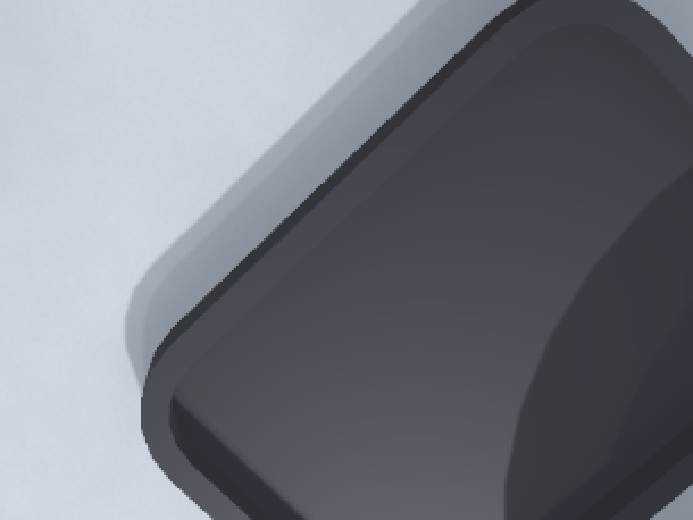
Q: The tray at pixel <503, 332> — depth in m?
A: Approximately 0.276 m.
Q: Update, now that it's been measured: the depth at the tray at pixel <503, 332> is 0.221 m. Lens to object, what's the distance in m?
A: Depth: 0.221 m.
